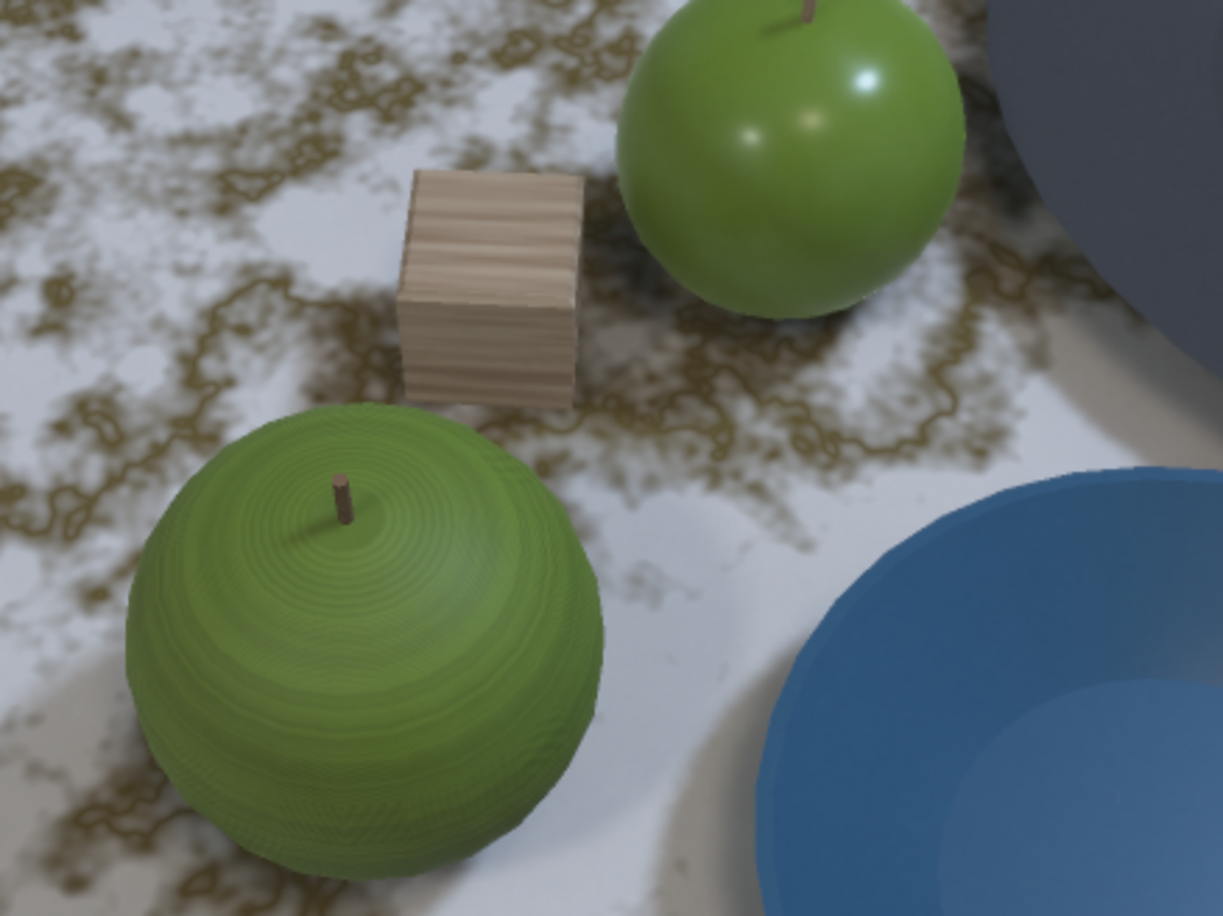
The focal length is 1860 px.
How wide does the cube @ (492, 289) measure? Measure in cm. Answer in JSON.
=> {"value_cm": 3.5}
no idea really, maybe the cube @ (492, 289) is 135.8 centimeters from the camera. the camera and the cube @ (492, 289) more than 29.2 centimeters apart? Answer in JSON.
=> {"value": true}
